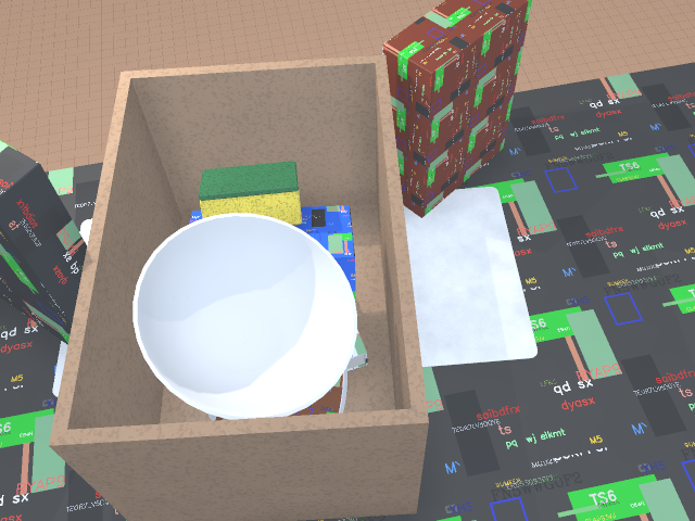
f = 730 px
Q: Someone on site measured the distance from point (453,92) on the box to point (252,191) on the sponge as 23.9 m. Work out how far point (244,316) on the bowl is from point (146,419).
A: ~16.3 cm
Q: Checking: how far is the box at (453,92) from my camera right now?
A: ~74.1 cm
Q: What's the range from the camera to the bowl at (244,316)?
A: ~61.4 cm
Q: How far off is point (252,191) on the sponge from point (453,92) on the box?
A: Roughly 23.9 cm. The 23.9 m figure must have the wrong number or unit.
